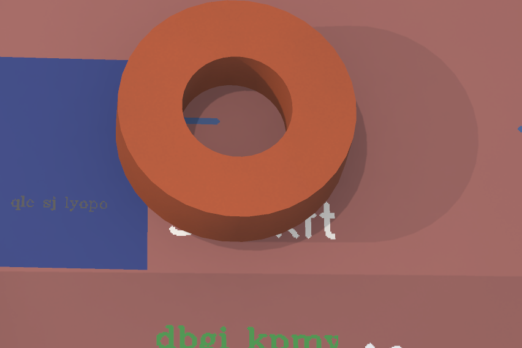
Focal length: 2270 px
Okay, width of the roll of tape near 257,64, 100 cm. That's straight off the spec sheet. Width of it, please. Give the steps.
100 cm can't be right, so I'll go by the picture.
Depth ≈ 65.2 cm
Edges: (117, 98), (351, 143)
Apparent size = √((351 − 117)² + (143 − 98)²) = 238 px
True size = depth × apparent size ÷ focal length = 65.2 × 238 ÷ 2270 = 6.8 cm
